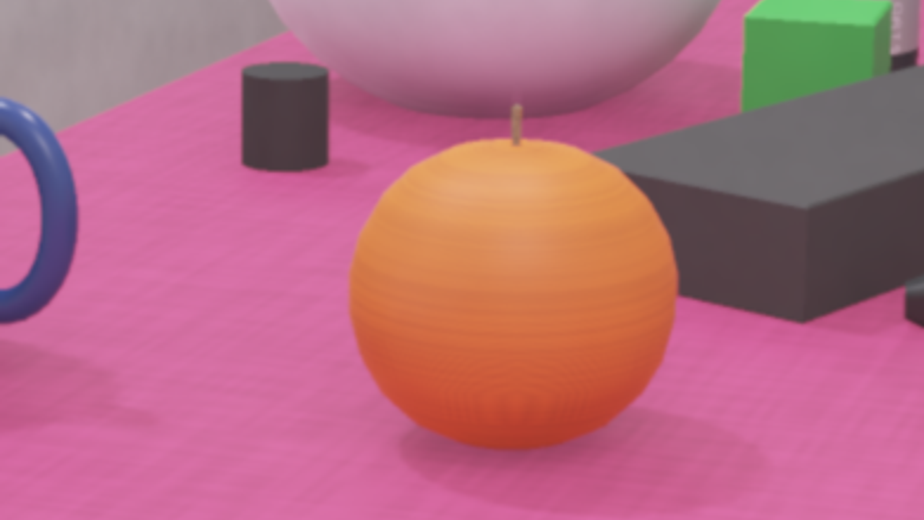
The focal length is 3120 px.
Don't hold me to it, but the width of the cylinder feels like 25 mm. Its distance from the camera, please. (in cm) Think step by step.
Actual size ≈ 2.9 cm
Endpoints: (242, 117), (327, 117)
Size in the image = 327 − 242 = 85 px
Depth = focal length × actual size ÷ size in the image = 3120 × 2.9 ÷ 85 = 106.4 cm
